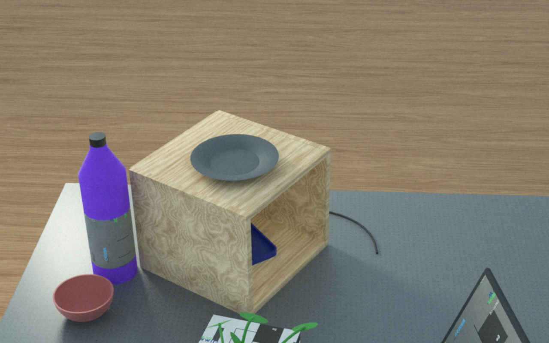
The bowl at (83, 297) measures 0.11 m across.
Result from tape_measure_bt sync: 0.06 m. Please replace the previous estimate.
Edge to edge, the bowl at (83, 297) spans 0.06 m.
